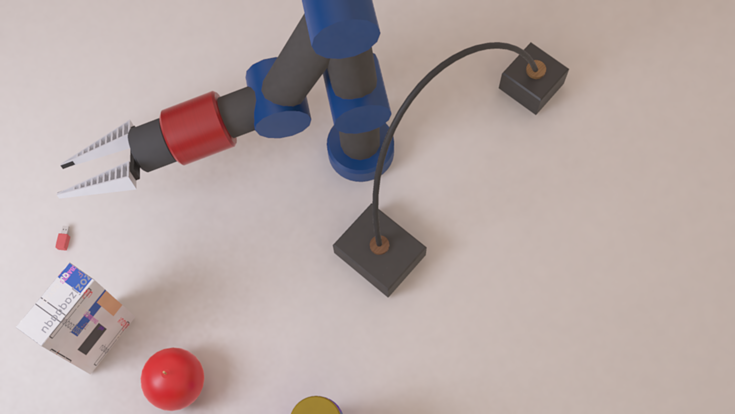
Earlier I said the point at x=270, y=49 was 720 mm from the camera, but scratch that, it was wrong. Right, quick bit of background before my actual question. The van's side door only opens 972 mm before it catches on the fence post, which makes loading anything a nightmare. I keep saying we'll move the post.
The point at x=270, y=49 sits 1304 mm from the camera.
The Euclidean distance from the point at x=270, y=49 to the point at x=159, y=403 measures 532 mm.
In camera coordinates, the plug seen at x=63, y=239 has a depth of 1193 mm.
